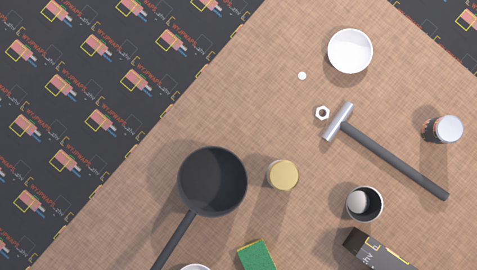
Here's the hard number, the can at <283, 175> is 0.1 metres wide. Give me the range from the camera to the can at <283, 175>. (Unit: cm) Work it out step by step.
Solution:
Real span ≈ 10.0 cm, as given
Edge pixels: (271, 163), (294, 186)
Span in the image = √((294 − 271)² + (186 − 163)²) = 33 px
Focal length ≈ 600 px
Depth = focal length × real span ÷ span in the image = 600 × 10.0 ÷ 33 = 181.8 cm
